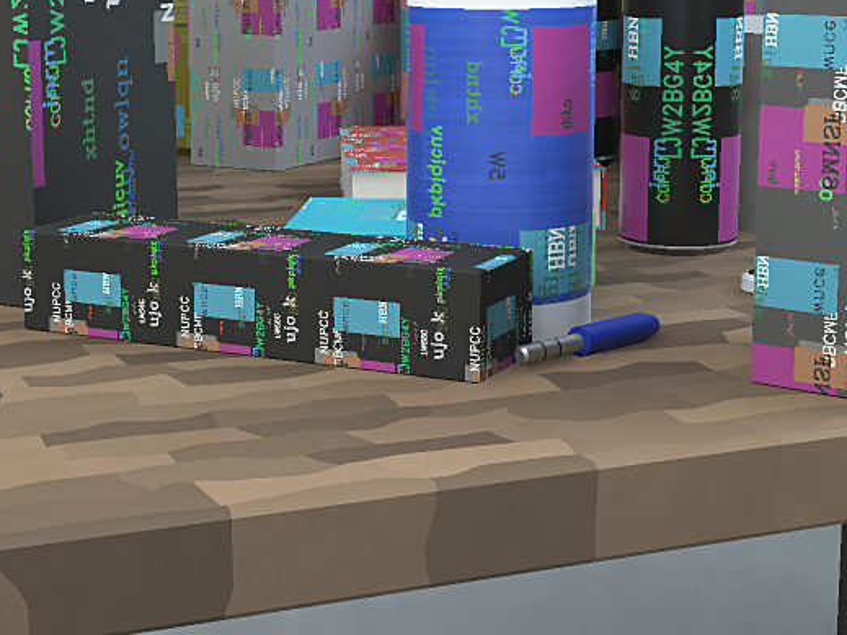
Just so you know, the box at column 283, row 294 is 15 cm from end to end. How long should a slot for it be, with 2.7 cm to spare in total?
17.7 cm
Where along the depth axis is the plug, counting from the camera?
50 cm
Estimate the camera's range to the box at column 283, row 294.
49.8 cm
